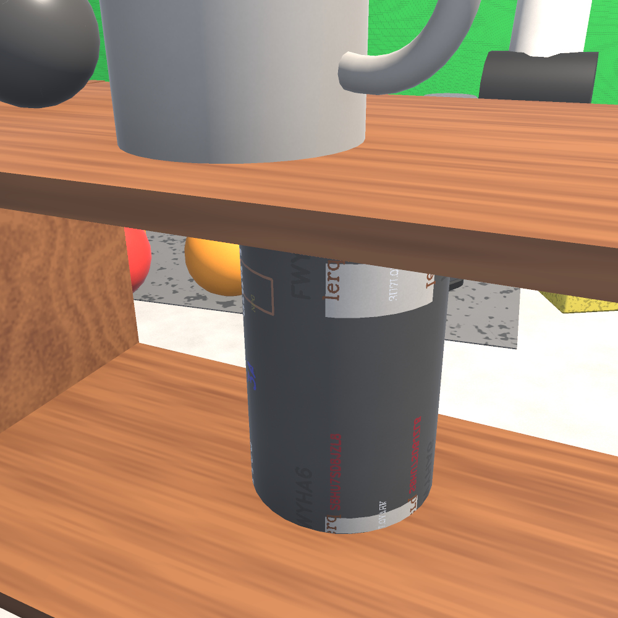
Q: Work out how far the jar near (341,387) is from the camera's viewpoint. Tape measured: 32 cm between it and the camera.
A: The camera is 32 cm from the jar near (341,387).
